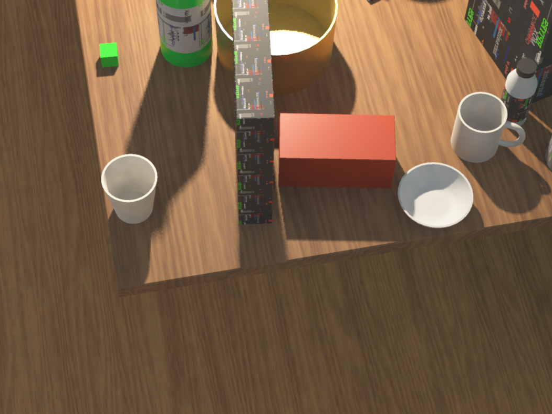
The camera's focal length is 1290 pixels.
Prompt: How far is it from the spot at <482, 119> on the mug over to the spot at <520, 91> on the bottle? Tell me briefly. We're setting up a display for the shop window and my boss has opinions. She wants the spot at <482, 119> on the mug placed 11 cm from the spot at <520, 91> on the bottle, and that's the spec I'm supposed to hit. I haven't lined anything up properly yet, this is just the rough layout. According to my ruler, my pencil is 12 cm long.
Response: Around 9 cm, point to point.

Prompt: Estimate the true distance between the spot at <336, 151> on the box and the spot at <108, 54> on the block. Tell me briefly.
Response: Looks like 43 cm.

